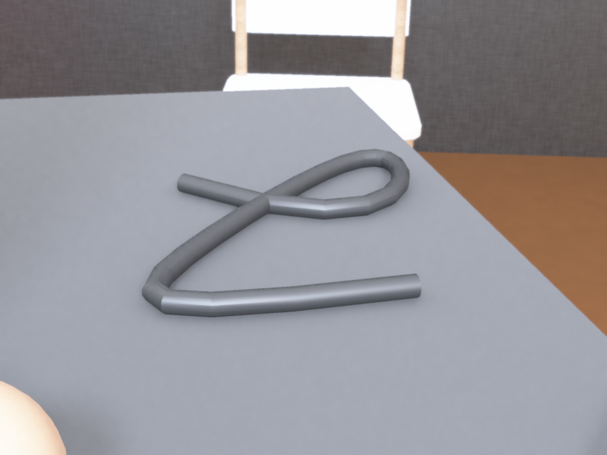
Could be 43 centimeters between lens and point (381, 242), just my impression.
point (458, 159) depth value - 315.6 centimeters
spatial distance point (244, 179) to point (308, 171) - 2.5 centimeters
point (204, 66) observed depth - 312.7 centimeters
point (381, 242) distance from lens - 28.2 centimeters
